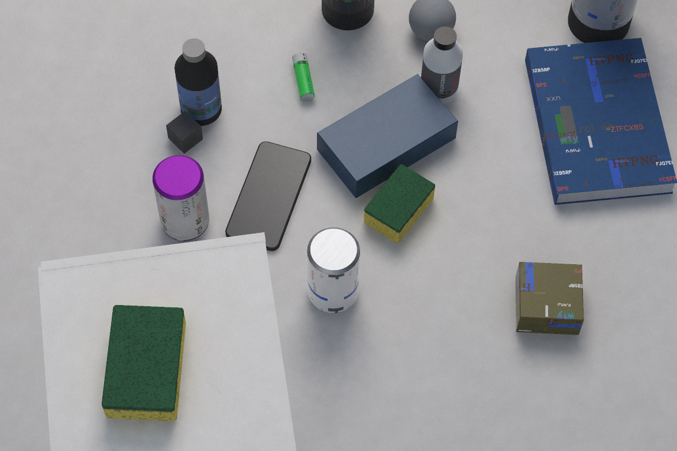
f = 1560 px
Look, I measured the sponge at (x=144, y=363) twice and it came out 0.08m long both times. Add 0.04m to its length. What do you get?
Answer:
0.12m
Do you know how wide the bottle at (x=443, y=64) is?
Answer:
around 0.04m
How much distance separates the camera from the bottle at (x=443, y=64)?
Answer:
around 1.57m
